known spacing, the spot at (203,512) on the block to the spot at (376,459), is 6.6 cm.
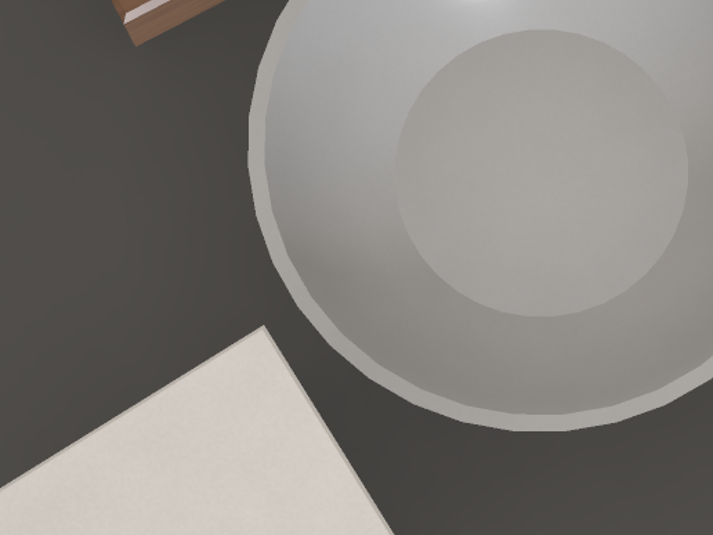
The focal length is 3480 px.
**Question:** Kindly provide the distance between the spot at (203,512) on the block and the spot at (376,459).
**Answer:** 6.6 cm

